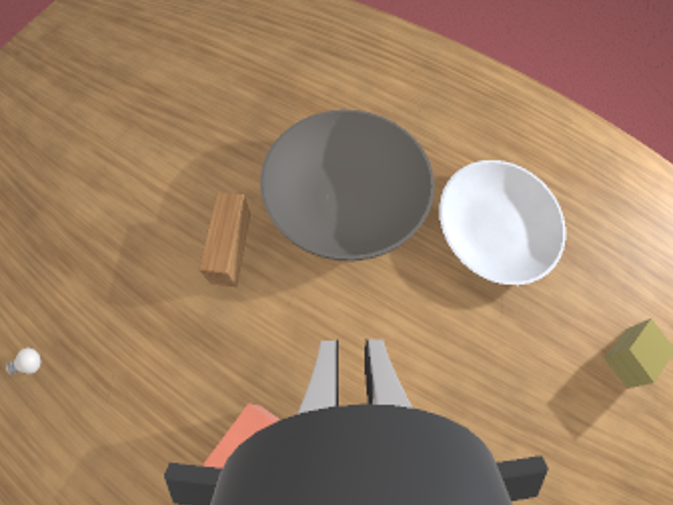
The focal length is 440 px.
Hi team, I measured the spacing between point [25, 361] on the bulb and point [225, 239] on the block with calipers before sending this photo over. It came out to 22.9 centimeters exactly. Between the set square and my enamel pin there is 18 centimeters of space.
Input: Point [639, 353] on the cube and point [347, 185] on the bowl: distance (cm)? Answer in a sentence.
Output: I get 32.1 centimetres.
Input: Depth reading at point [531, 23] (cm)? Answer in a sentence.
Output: The depth is 180.8 centimetres.
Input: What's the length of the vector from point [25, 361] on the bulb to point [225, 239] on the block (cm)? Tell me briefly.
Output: From what you told me, 22.9 centimetres.
